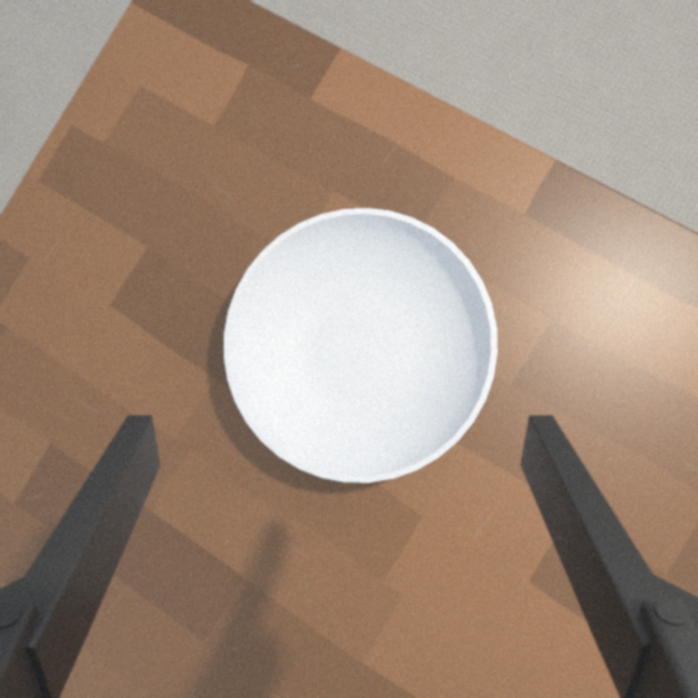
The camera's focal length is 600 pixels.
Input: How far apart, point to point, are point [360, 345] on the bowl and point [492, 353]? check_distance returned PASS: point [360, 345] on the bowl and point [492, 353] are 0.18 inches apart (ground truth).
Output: 0.18 inches can't be right. It looks like about 3 inches.
